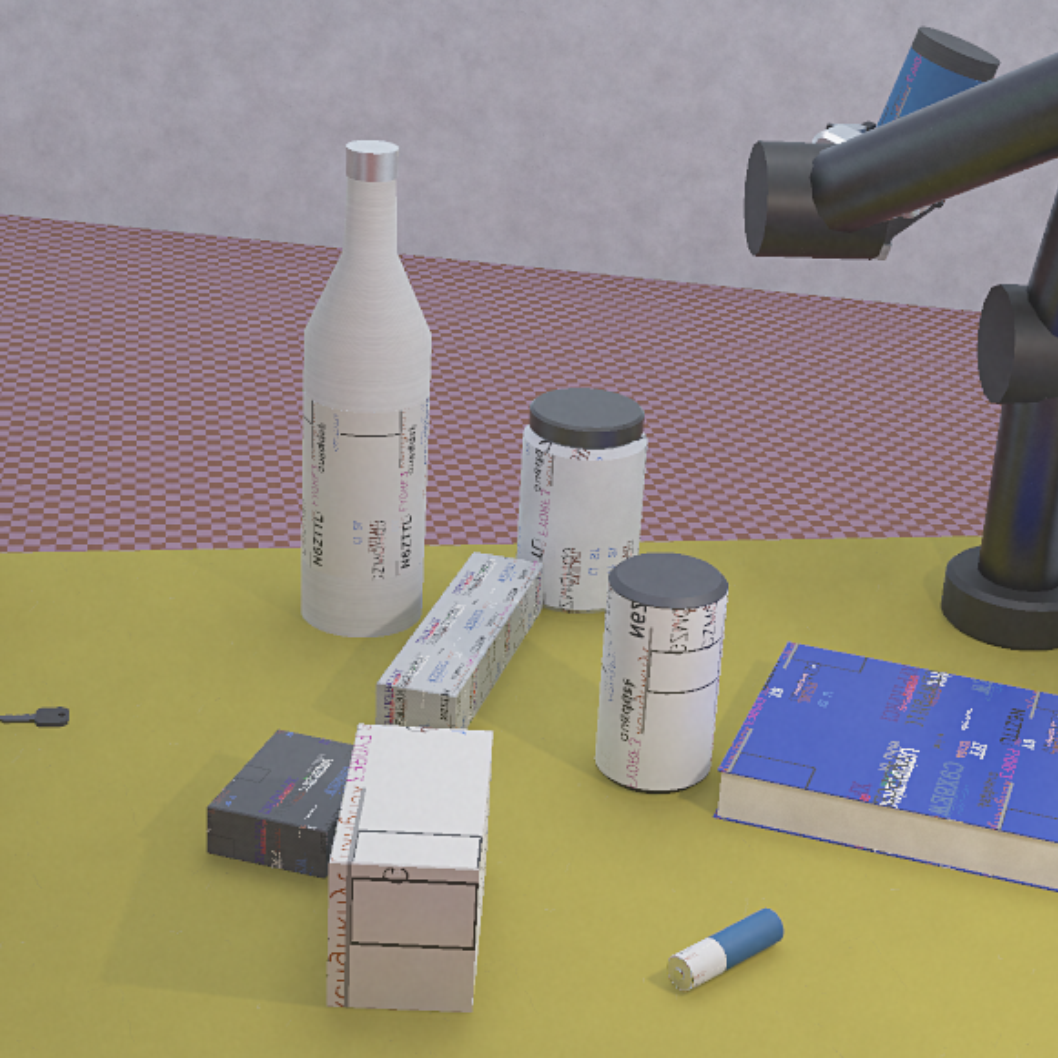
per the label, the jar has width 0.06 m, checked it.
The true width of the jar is 0.06 m.
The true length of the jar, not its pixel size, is 0.11 m.
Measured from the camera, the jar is 1.06 m away.
